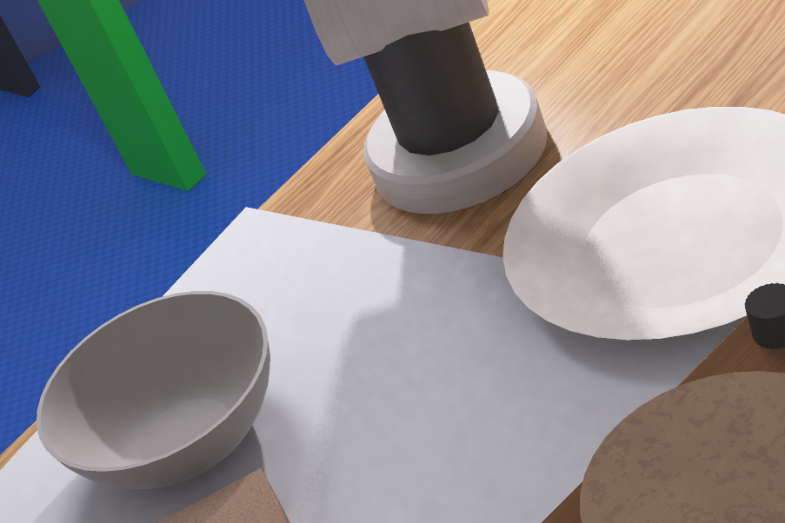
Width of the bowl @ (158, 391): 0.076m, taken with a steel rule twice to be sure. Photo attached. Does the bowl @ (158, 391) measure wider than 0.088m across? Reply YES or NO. NO.
